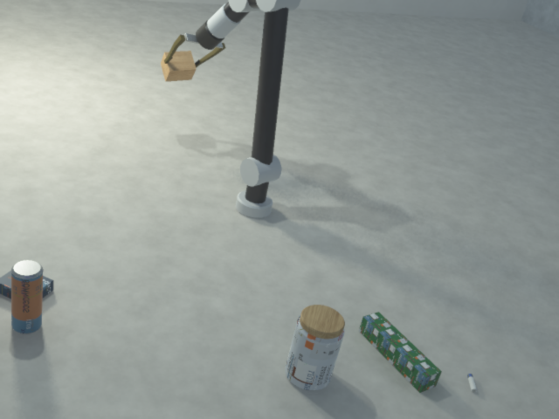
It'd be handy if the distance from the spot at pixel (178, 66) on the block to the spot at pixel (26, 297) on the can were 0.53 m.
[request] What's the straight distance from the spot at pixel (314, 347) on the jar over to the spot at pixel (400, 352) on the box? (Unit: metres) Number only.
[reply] 0.23
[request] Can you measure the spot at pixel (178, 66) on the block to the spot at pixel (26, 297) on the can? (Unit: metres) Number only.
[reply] 0.87
